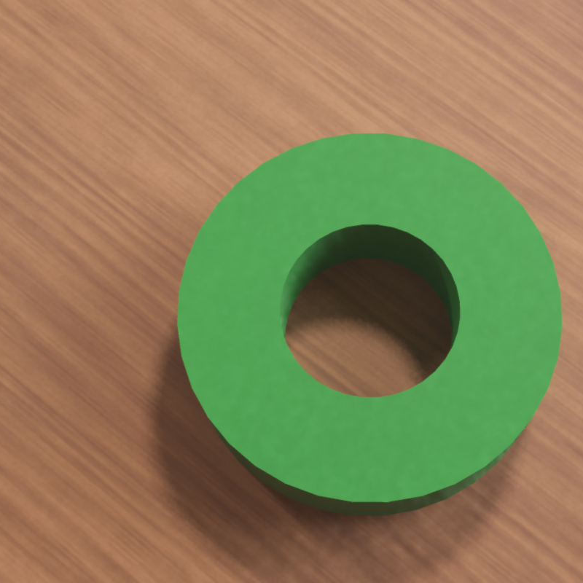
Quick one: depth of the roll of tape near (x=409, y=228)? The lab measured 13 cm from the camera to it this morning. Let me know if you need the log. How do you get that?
Distance from the camera = 13.0 cm, as given
There's nothing to calculate: the depth is 13.0 cm.
